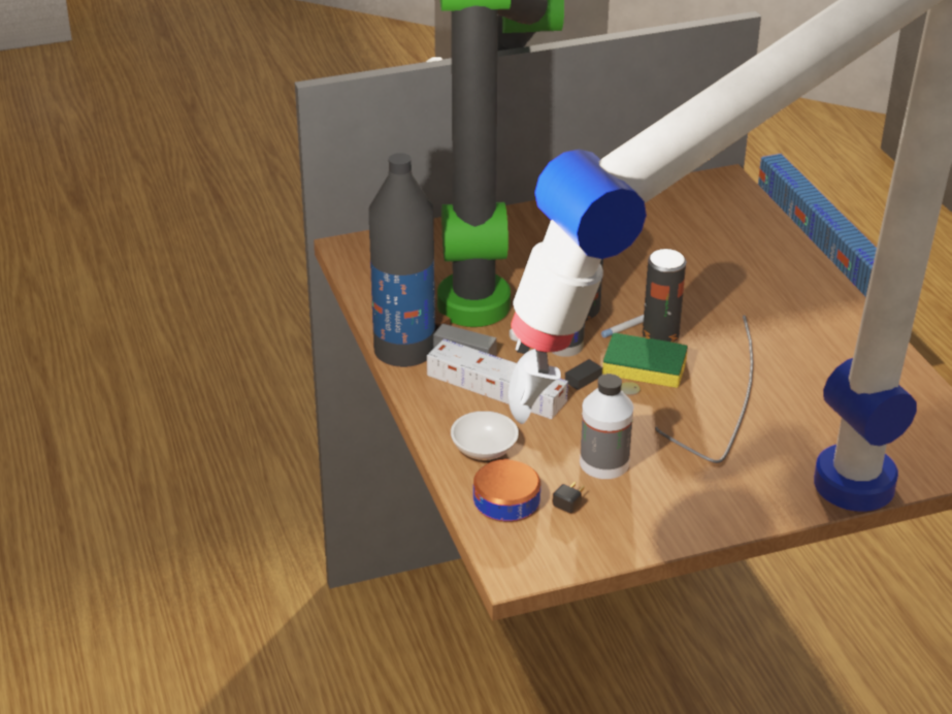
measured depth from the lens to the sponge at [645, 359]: 2.27 meters.
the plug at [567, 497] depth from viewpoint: 2.04 meters.
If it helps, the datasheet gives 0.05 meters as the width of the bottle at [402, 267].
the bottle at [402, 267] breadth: 0.05 meters.
